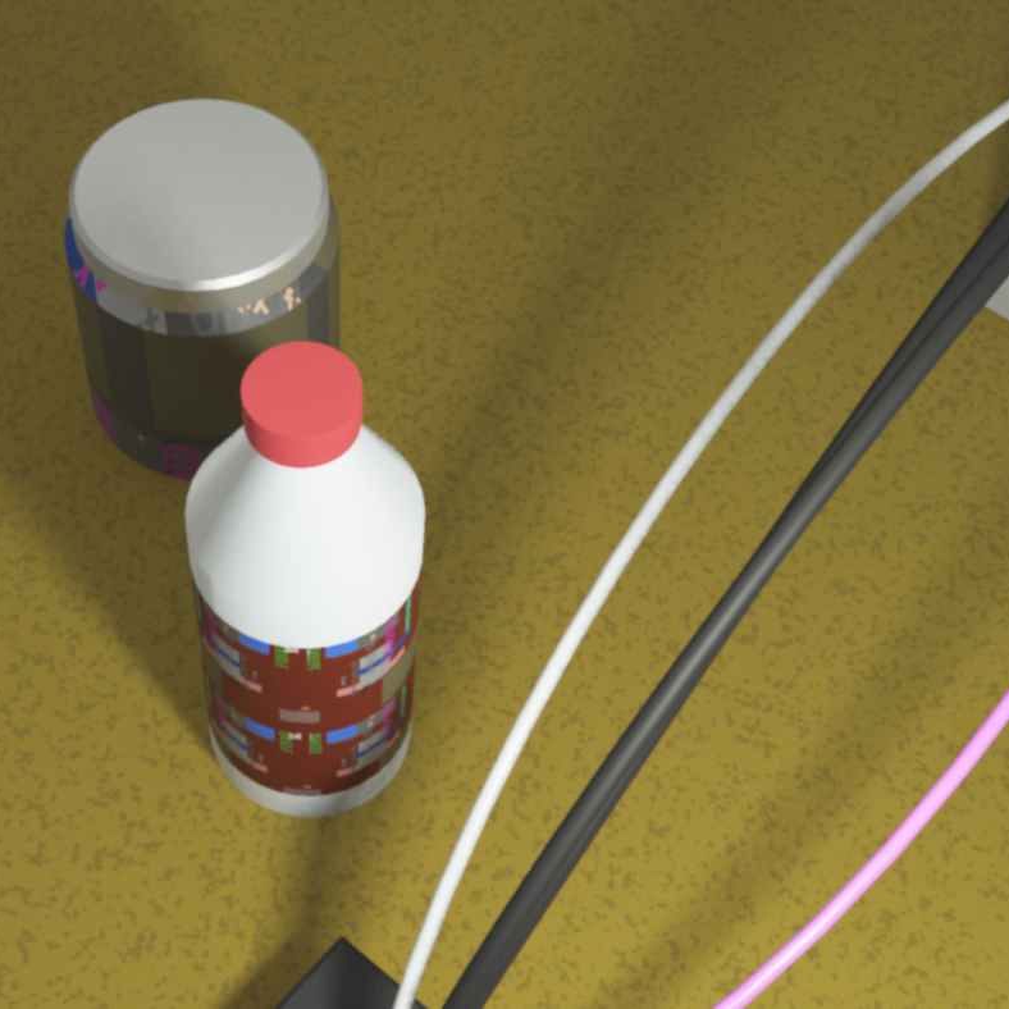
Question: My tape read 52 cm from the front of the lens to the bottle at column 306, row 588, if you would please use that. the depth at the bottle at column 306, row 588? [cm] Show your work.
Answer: Distance from the camera = 52.0 cm (your figure)
No estimate is needed, so the answer is 52.0 cm.
